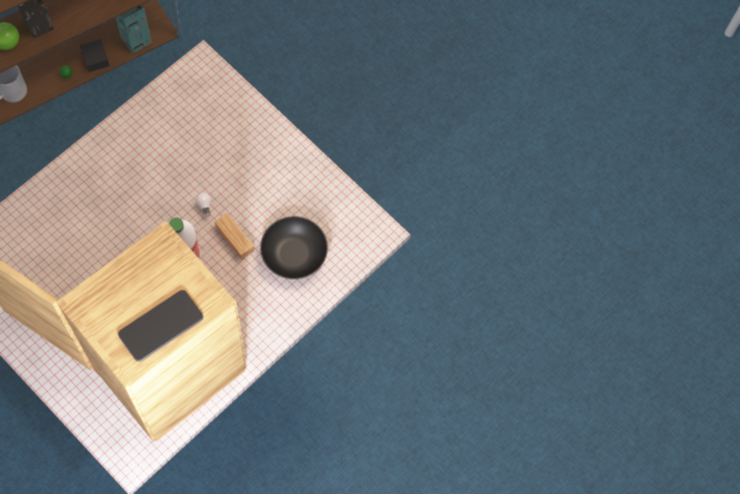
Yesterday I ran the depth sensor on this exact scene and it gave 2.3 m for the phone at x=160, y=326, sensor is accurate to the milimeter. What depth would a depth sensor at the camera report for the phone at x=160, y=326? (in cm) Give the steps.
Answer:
Depth: about 230.0 cm (from the question)
Answer: 230.0 cm
